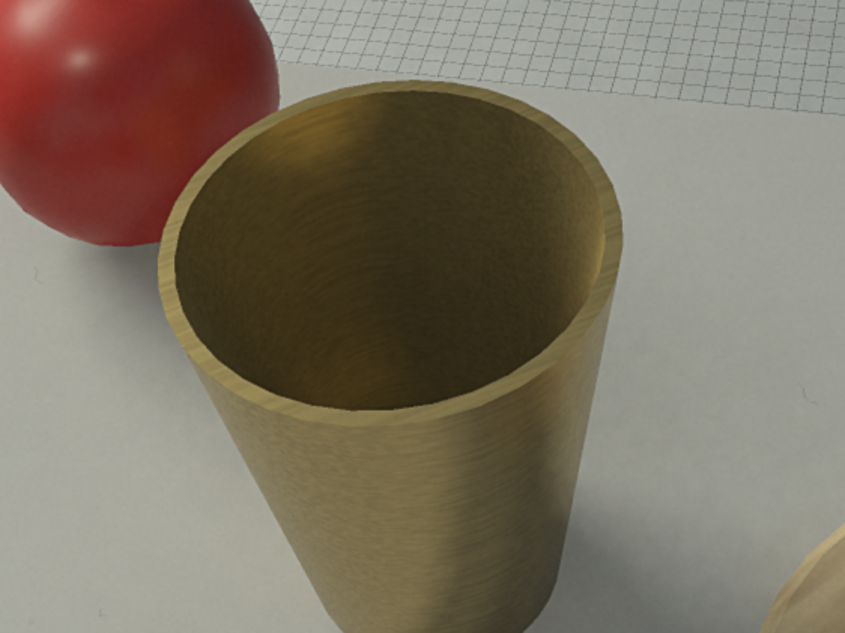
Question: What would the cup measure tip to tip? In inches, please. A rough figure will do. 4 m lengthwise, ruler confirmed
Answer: Roughly 4 in. The 4 m figure must have the wrong number or unit.

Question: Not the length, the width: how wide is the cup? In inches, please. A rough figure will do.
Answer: roughly 3 in

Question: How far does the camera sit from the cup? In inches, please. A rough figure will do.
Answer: roughly 13 in

